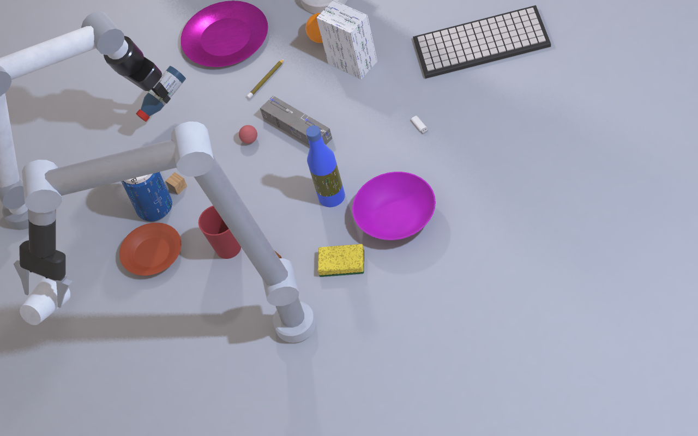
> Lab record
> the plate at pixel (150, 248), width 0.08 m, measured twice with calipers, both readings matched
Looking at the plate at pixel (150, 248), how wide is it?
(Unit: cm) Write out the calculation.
Real size = 8.0 cm (as stated)
No estimate is needed, so the answer is 8.0 cm.
